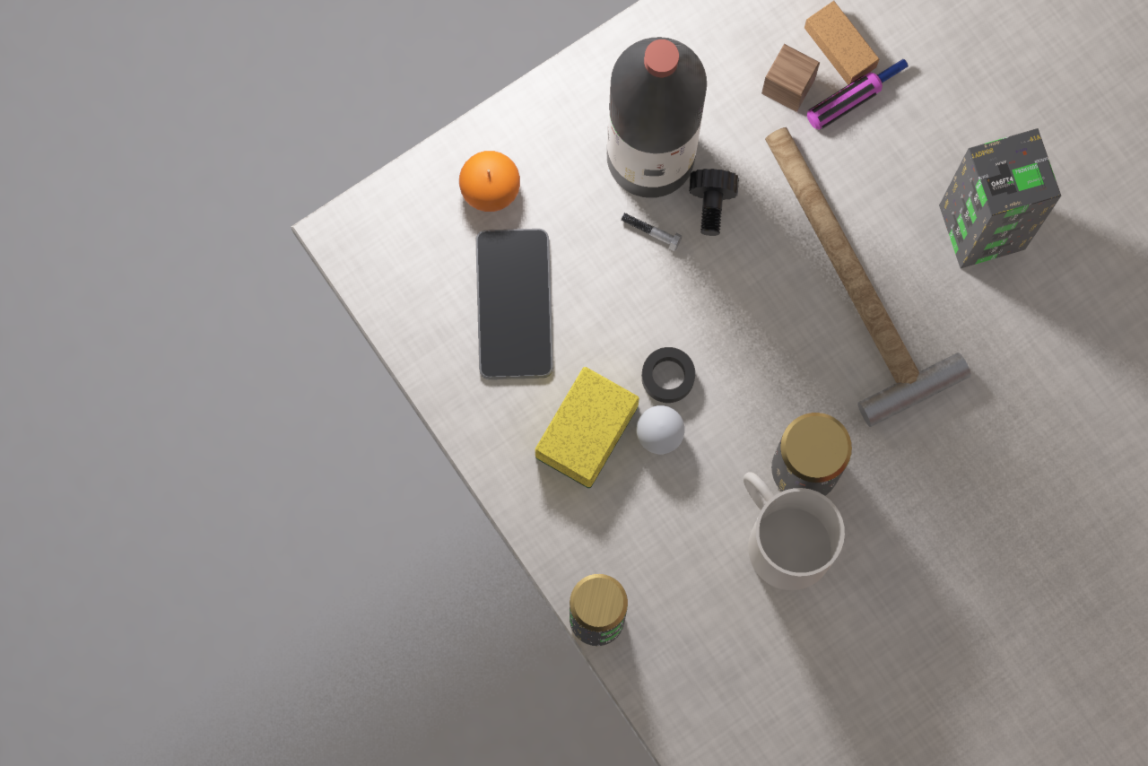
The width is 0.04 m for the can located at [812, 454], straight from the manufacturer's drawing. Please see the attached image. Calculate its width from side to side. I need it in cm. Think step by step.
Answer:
Real span: about 4.0 cm (from the question)
So the width is 4.0 cm.
